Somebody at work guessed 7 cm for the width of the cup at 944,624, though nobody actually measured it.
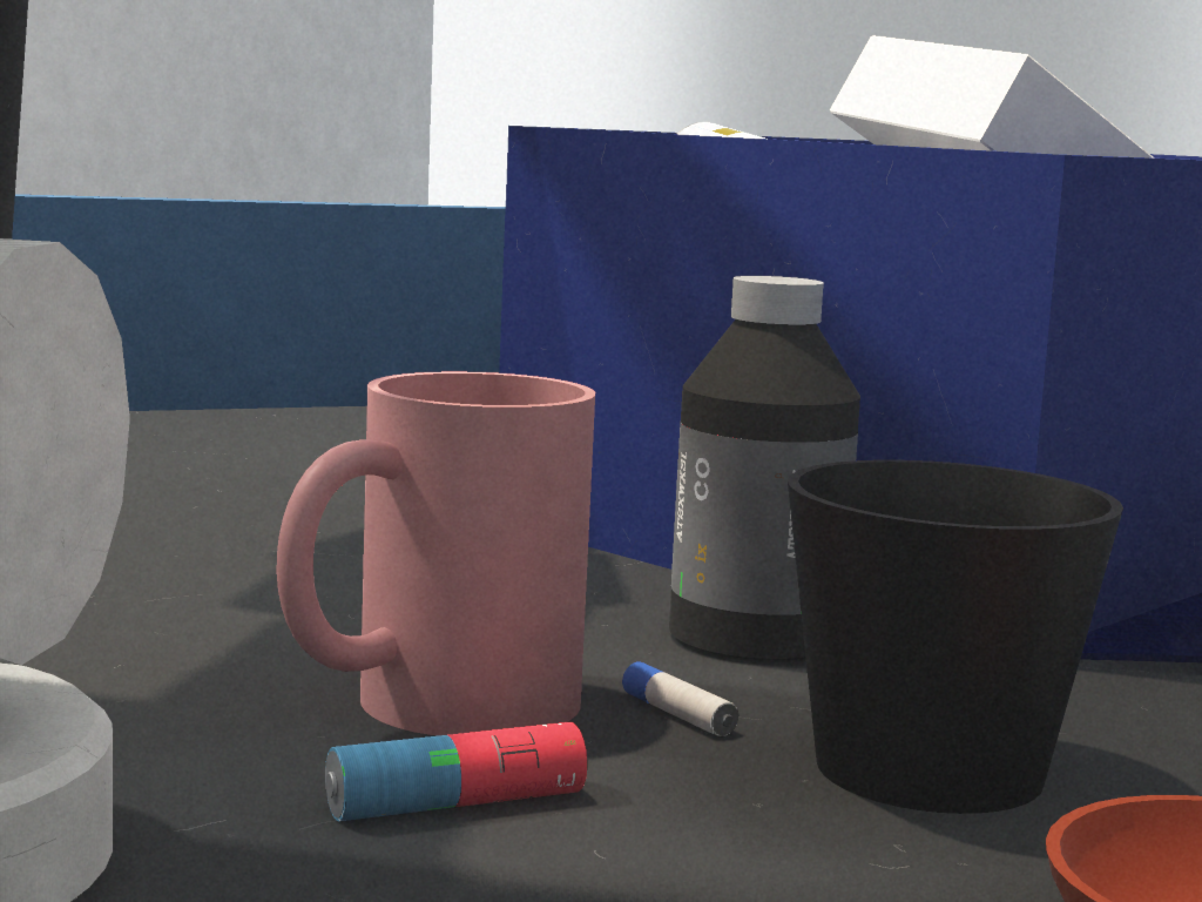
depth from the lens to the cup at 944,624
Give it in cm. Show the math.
Real span ≈ 7.3 cm
Edge pixels: (802, 621), (1082, 652)
Span in the image = √((1082 − 802)² + (652 − 621)²) = 282 px
Focal length ≈ 1790 px
Depth = focal length × real span ÷ span in the image = 1790 × 7.3 ÷ 282 = 46.3 cm
